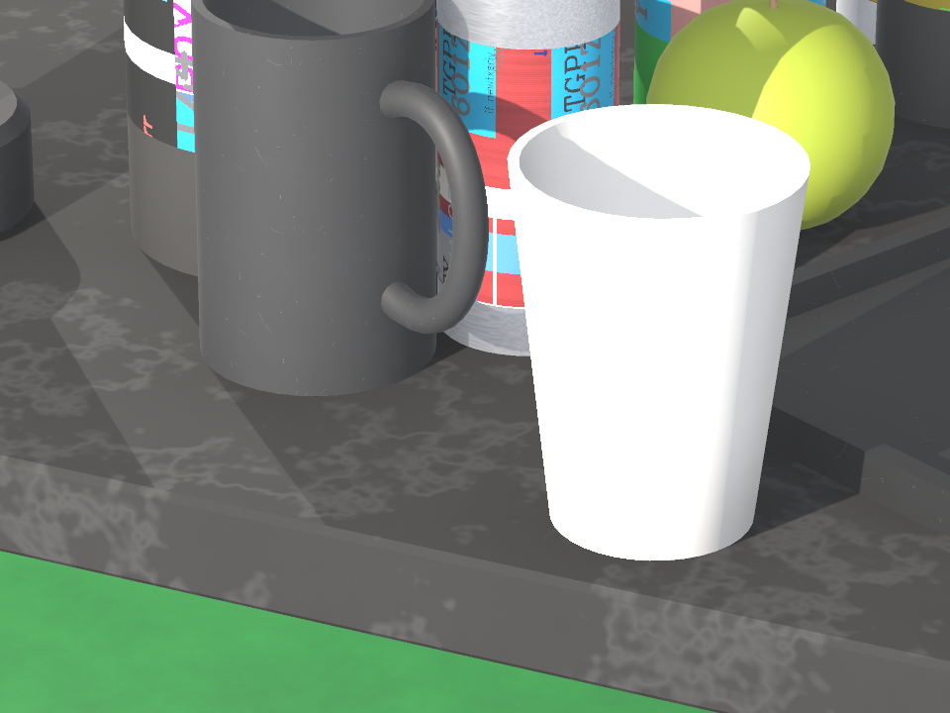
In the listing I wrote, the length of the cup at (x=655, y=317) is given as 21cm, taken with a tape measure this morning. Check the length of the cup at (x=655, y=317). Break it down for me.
Physical size ≈ 21.0 cm (your figure)
No estimate is needed, so the answer is 21.0 cm.
